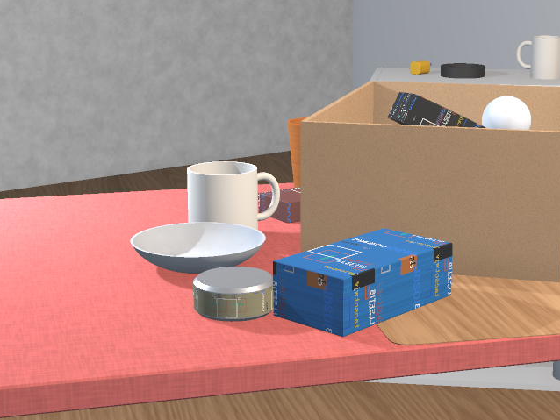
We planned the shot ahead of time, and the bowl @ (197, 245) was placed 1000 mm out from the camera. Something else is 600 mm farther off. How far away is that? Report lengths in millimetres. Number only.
1600

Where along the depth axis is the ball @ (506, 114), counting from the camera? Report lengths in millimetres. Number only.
1092

